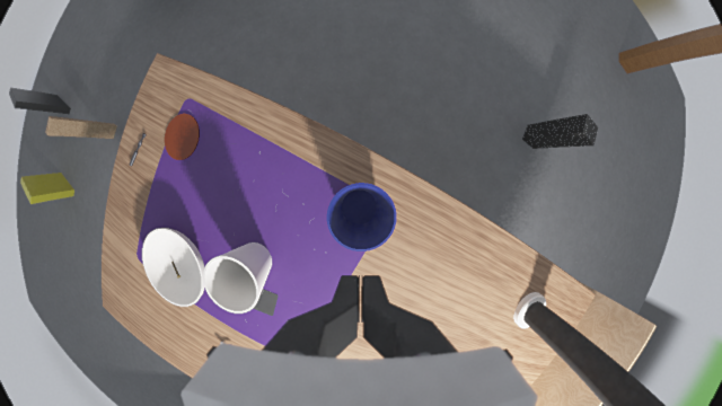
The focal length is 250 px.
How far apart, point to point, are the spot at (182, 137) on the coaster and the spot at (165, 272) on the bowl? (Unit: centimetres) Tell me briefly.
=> Straight line: 28.1 cm.
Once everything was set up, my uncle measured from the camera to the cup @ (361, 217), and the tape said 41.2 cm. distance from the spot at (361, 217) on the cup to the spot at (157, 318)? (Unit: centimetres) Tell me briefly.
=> 57.3 cm
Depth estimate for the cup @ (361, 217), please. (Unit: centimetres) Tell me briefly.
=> 41.2 cm.
